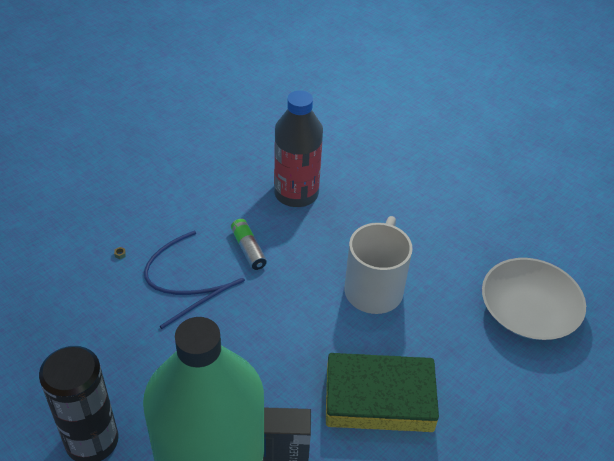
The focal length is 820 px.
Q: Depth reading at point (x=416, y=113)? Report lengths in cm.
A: 119.5
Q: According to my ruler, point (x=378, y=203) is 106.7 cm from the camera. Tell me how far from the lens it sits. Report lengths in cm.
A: 106.7
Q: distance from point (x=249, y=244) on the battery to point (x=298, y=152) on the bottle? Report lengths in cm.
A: 12.6
